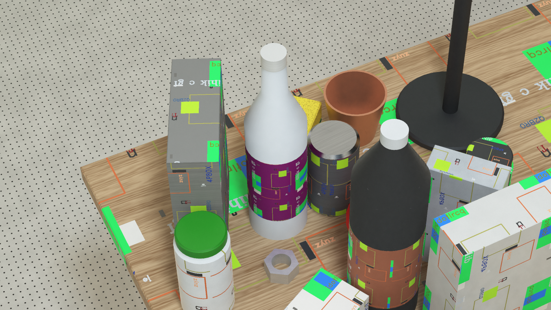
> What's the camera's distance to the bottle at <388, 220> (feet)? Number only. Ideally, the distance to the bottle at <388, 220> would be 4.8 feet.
4.6
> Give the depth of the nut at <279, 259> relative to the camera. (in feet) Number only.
5.3
